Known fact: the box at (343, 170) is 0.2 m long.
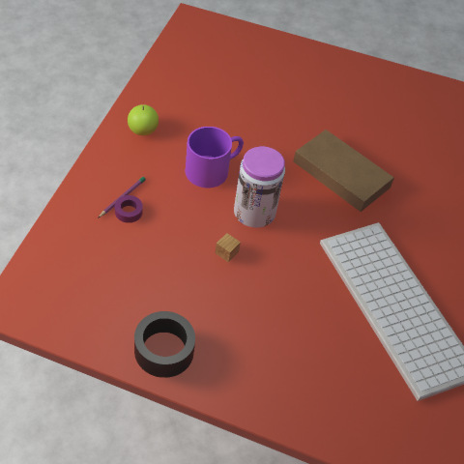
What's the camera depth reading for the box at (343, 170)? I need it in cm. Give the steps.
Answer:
Actual size ≈ 20.0 cm (given)
Edge pixels: (307, 143), (379, 196)
Size in the image = √((379 − 307)² + (196 − 143)²) = 89 px
Focal length ≈ 820 px
Depth = focal length × actual size / size in the image = 820 × 20.0 / 89 = 184.3 cm
